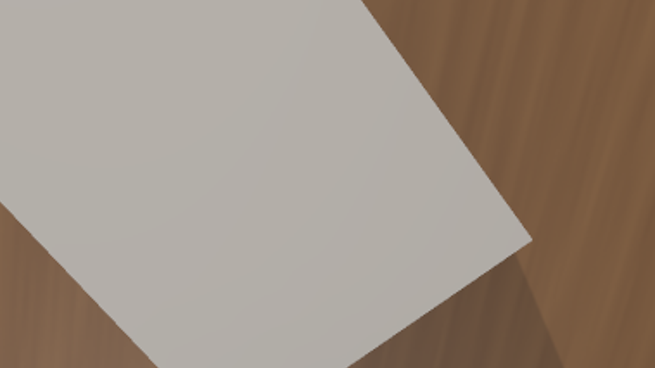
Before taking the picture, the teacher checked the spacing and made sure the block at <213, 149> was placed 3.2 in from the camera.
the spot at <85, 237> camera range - 3.3 in.
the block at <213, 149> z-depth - 3.2 in.
